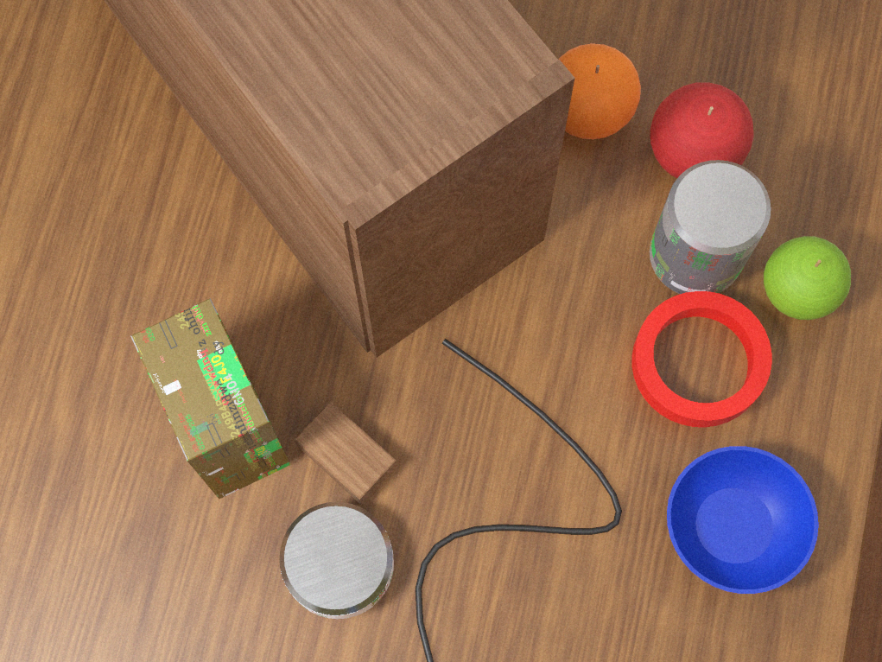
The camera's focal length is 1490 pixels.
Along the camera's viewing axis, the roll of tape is 1158 millimetres out.
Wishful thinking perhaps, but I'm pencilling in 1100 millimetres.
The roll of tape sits 1158 millimetres from the camera.
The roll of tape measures 102 millimetres across.
